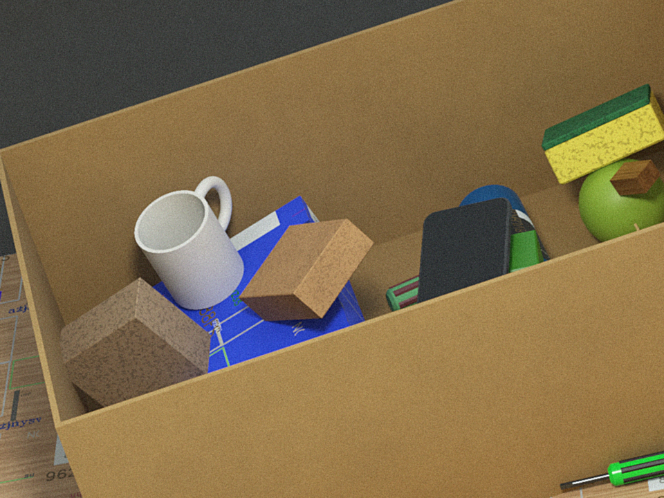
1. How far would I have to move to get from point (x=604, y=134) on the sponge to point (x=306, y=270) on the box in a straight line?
0.32 m
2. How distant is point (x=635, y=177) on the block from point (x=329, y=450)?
0.4 m
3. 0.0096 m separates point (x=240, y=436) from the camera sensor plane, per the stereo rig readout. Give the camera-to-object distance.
It looks closer to 2.21 m, so I'd double-check that 0.0096 m.
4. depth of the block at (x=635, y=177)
2.45 m
